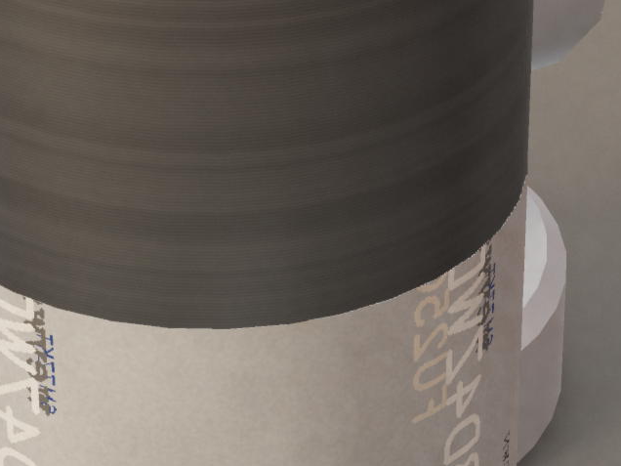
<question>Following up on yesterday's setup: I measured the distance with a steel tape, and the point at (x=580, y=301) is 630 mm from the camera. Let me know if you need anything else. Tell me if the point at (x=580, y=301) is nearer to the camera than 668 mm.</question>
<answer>yes</answer>
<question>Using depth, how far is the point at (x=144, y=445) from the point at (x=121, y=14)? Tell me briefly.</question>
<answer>I get 58 mm.</answer>
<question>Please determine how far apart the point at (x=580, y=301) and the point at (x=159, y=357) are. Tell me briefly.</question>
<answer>251 mm</answer>
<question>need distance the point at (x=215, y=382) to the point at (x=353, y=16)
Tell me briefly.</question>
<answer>It comes to 49 mm.</answer>
